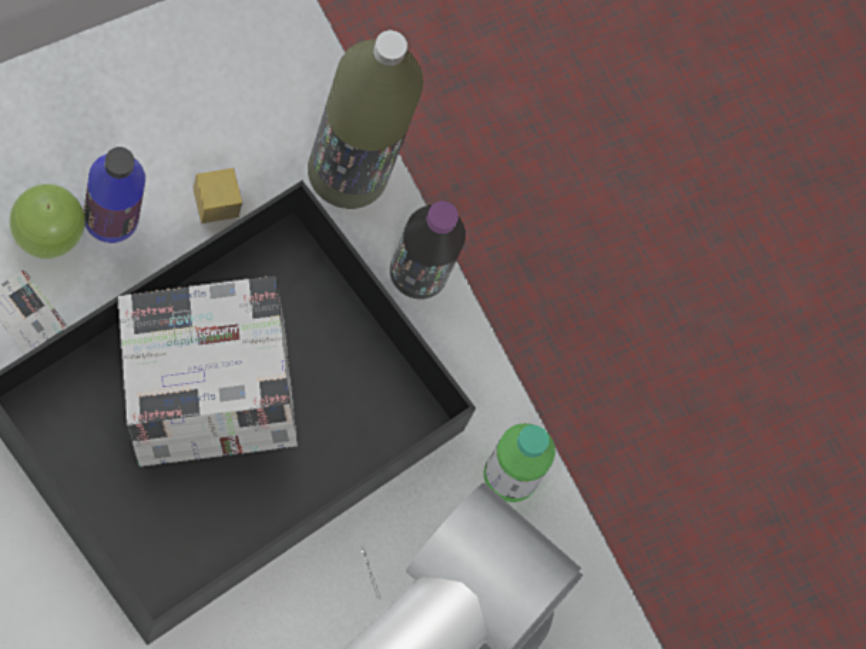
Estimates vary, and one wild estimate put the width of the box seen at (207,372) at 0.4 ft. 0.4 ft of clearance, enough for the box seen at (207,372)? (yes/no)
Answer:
no
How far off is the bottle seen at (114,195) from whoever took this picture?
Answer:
The camera is separated from the bottle seen at (114,195) by 9.5 ft.
